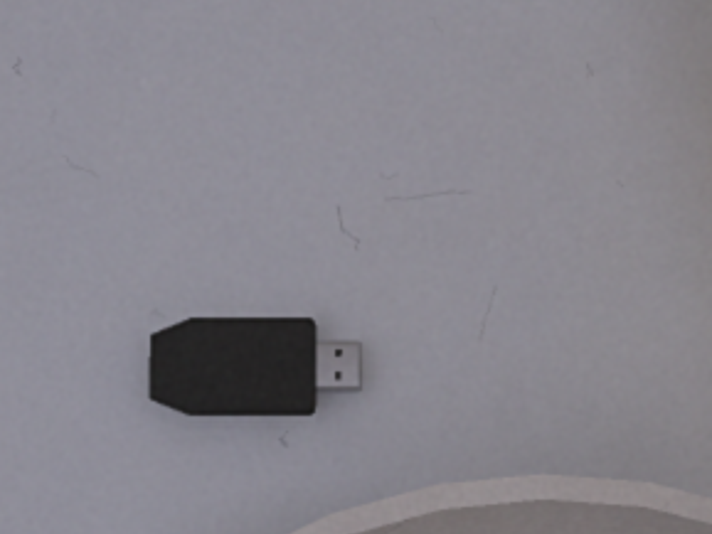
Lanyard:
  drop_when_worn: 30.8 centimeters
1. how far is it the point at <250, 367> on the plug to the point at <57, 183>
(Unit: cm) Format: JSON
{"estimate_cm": 4.5}
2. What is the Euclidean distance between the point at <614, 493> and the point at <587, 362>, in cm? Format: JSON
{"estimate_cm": 5.5}
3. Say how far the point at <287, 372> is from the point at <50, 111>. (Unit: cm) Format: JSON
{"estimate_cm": 6}
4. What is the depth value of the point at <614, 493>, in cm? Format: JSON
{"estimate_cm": 14.1}
